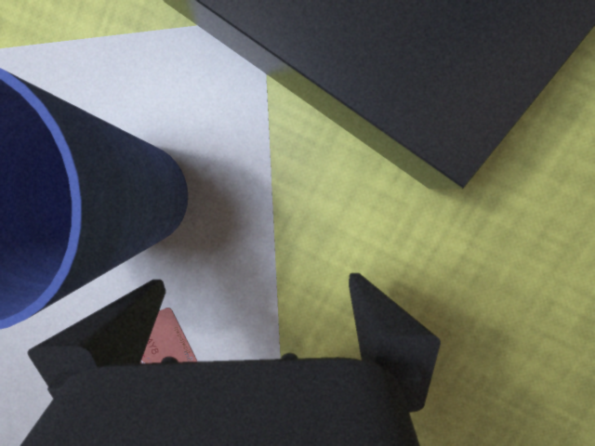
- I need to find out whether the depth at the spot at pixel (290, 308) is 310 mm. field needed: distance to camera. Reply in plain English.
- Roughly 189 mm.
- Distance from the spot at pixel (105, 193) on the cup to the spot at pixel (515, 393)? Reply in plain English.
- It's about 230 mm.
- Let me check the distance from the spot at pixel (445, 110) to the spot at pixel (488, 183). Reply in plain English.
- 69 mm
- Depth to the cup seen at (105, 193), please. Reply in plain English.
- The depth is 106 mm.
